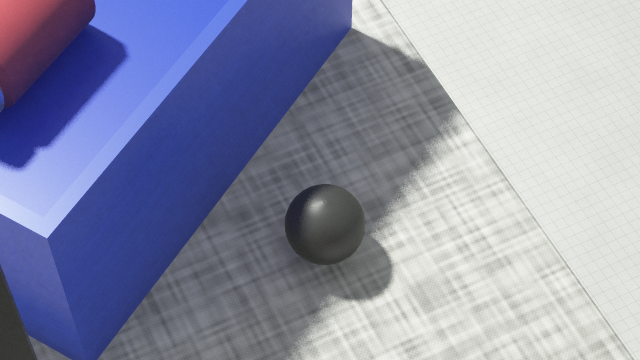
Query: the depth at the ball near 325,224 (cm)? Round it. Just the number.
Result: 64
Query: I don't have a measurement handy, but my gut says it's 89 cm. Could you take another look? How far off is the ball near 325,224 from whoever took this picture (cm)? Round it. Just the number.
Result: 64
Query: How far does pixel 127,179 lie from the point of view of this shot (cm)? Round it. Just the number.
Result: 58
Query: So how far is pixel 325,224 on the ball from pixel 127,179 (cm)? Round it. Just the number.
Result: 11
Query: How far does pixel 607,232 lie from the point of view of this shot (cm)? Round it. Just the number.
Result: 141
